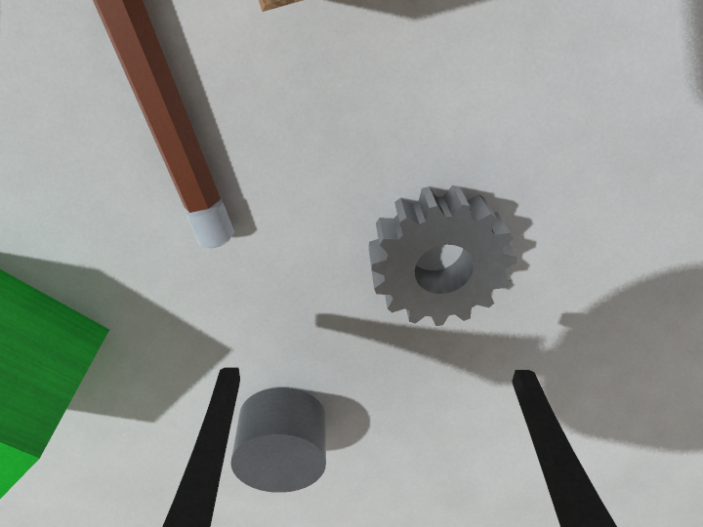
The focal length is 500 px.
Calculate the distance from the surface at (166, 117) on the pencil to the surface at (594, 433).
roughly 173 mm
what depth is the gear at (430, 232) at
119 mm, roughly.
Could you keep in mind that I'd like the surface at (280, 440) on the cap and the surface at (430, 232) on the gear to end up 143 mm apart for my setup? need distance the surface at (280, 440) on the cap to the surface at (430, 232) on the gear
Estimated: 76 mm.
